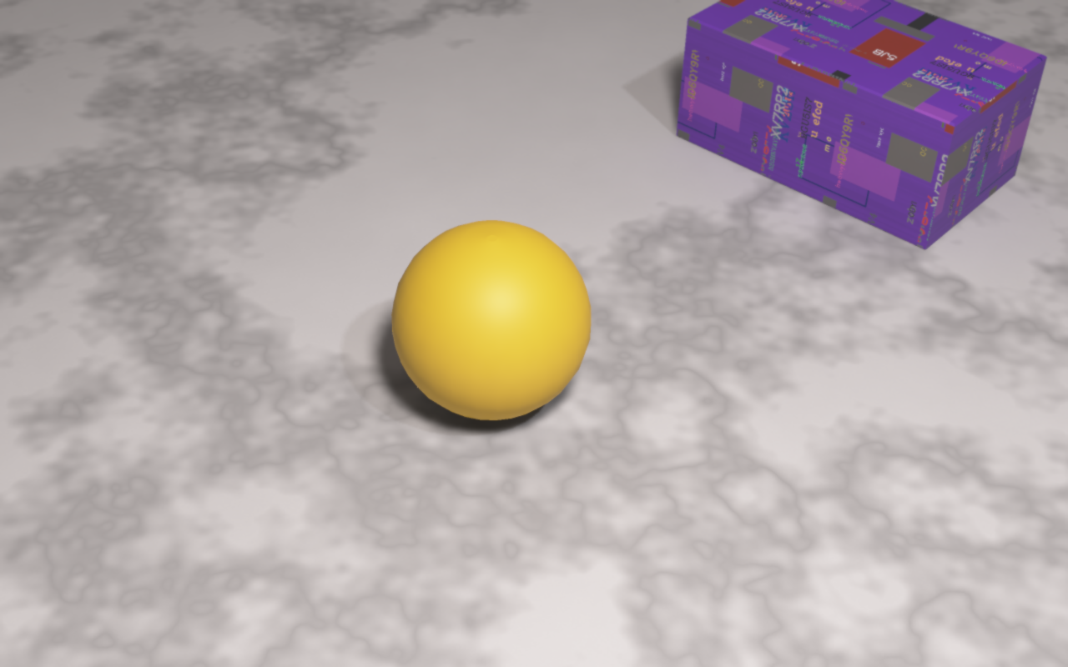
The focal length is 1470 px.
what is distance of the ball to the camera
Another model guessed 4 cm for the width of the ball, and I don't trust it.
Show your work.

True size ~ 6.4 cm
Opposite edges: (392, 320), (591, 320)
Size in the image = 591 - 392 = 199 px
Distance from the camera = focal length * true size / size in the image = 1470 * 6.4 / 199 = 47.3 cm
